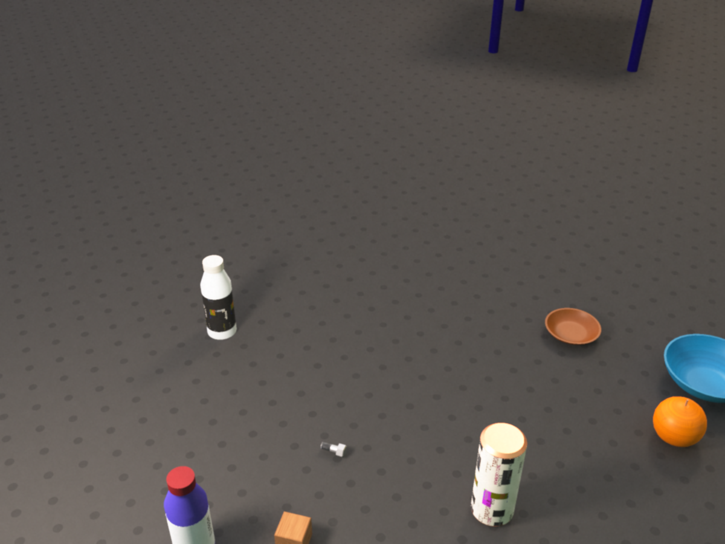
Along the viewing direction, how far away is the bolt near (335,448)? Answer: ~41 inches
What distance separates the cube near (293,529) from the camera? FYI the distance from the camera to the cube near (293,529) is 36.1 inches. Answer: 36.1 inches
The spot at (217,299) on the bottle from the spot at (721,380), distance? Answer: ~30 inches
